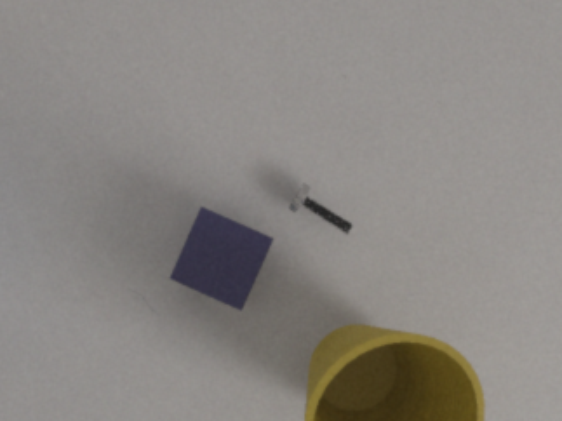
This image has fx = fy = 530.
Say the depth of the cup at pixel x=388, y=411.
23.4 cm
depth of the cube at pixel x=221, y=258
21.8 cm
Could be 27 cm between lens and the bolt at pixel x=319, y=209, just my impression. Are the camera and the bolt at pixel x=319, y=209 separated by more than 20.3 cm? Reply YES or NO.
YES
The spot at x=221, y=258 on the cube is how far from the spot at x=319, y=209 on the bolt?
5.5 cm
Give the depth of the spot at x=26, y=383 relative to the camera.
24.2 cm
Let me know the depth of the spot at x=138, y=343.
24.7 cm
